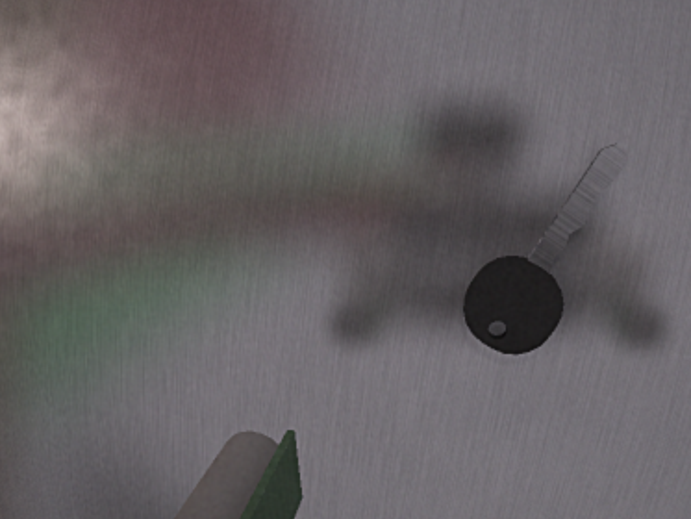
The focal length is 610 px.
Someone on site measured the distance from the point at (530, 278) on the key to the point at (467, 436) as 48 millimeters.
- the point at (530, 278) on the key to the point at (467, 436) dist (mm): 48
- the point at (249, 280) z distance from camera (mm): 164
